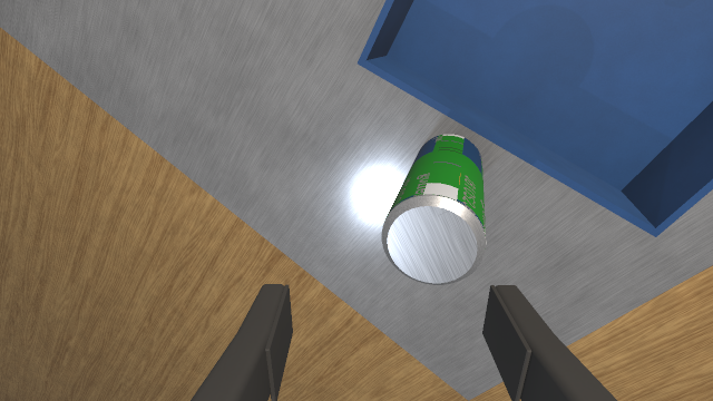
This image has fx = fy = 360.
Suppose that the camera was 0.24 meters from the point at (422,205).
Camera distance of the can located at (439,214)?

approx. 0.239 meters

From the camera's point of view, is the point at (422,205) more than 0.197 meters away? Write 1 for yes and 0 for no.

1

